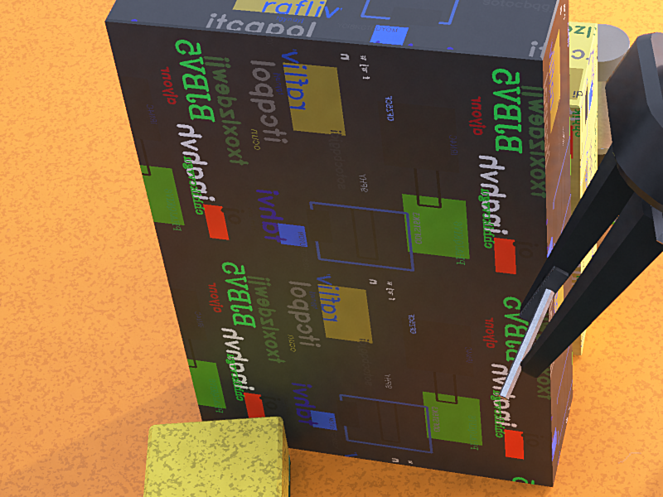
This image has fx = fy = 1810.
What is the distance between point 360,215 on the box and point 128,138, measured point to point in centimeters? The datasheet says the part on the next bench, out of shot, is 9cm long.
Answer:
34.5 centimetres
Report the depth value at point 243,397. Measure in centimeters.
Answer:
88.7 centimetres
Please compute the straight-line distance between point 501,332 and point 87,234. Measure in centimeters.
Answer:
31.7 centimetres
